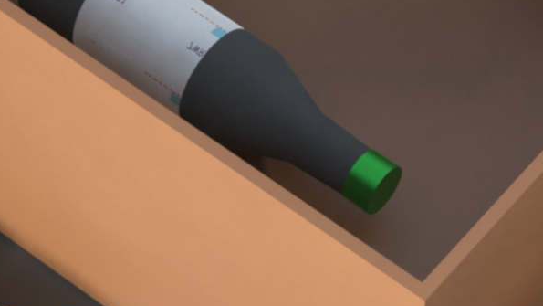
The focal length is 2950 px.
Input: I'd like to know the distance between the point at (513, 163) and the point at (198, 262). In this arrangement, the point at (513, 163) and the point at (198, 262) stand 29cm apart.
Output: 29cm.
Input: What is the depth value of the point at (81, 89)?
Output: 169cm.
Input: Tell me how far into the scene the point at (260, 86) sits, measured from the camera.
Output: 190cm.
